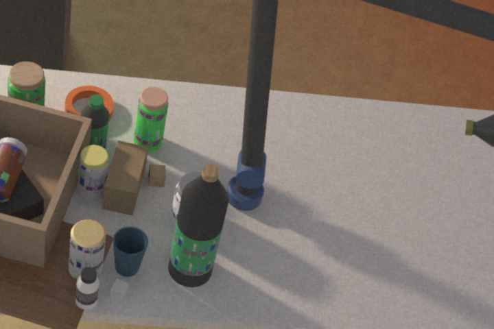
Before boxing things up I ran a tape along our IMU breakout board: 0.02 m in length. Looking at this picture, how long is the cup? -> about 0.1 m
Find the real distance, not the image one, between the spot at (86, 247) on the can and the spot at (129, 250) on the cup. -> about 0.14 m
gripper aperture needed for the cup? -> about 0.06 m
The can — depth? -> about 2.18 m
